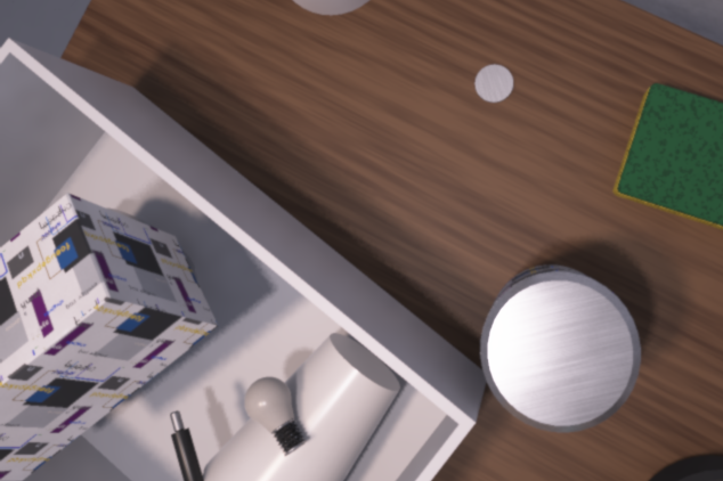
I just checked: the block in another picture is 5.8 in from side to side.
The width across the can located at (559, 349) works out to 3 in.
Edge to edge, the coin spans 1 in.
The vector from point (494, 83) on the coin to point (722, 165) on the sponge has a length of 6 in.
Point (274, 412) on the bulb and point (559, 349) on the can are 6 in apart.
